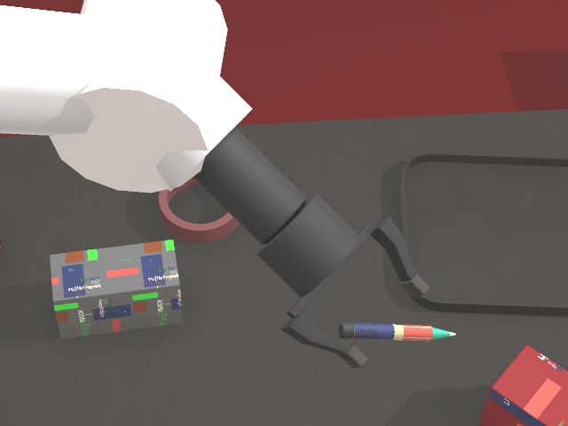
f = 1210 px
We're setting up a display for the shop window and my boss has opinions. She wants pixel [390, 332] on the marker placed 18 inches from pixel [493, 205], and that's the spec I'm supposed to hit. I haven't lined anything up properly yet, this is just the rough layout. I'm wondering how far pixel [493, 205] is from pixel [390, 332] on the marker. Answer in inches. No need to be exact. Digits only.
22
